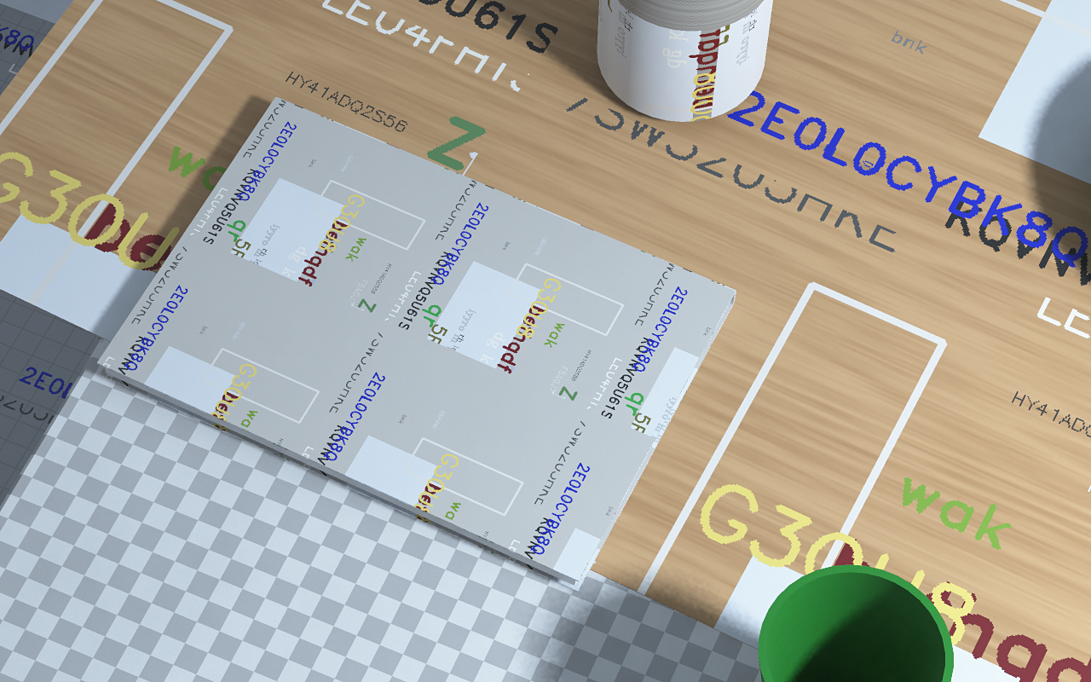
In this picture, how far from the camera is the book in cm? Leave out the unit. 111.3
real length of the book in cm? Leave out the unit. 21.7
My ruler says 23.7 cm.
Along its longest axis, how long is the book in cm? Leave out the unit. 23.7
